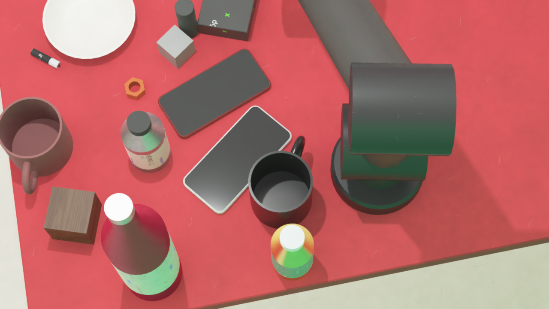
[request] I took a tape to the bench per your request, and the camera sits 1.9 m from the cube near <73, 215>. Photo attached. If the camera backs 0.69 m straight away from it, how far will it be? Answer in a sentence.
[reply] Going by the figure you gave, it's 2.59 m.
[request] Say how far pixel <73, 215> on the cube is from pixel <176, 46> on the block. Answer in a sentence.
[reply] Going straight from pixel <73, 215> on the cube to pixel <176, 46> on the block covers 0.37 m.
